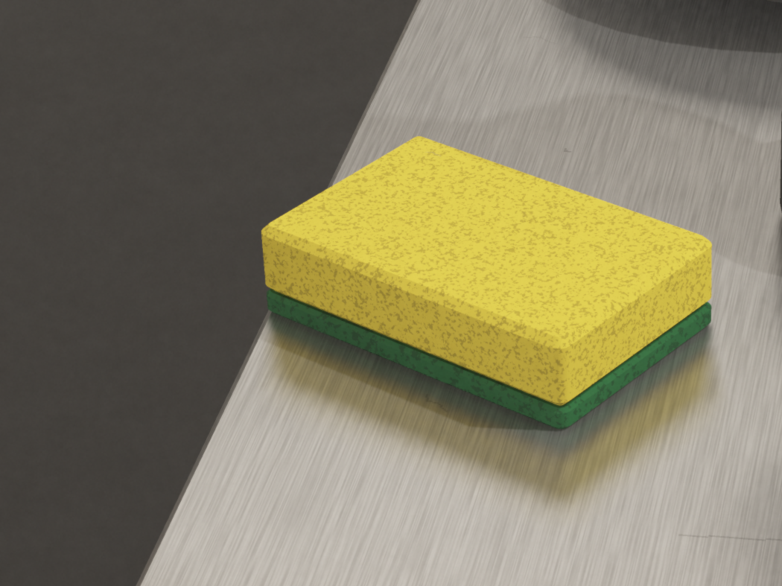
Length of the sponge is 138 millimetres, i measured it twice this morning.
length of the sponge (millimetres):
138
